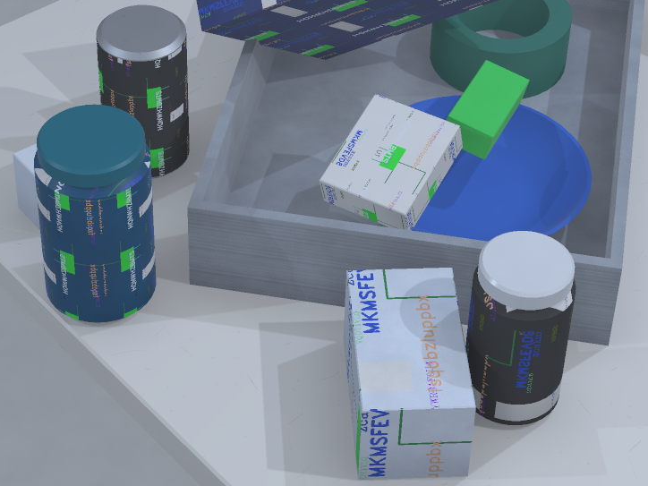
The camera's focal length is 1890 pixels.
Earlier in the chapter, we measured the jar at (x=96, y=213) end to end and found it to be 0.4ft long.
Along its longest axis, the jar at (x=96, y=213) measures 0.4ft.
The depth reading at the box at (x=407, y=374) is 3.1ft.
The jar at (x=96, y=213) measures 0.2ft across.
